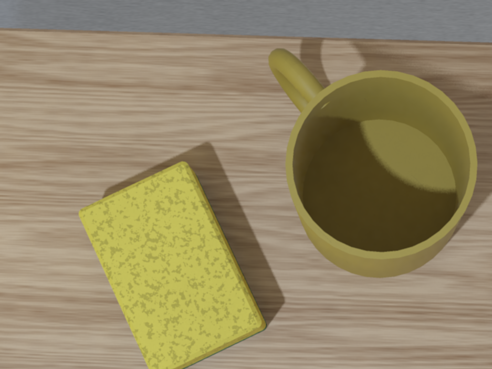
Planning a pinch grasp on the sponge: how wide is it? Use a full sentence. Measured across, the sponge comes to 2.3 in.
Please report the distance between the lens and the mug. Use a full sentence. Measured from the camera, the mug is 25.2 in away.
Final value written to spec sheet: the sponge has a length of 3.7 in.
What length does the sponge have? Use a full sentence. The true length of the sponge, not its pixel size, is 3.7 in.
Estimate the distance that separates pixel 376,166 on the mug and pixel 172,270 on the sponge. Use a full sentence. Measured in 3D, the distance from pixel 376,166 on the mug to pixel 172,270 on the sponge is 4.8 in.
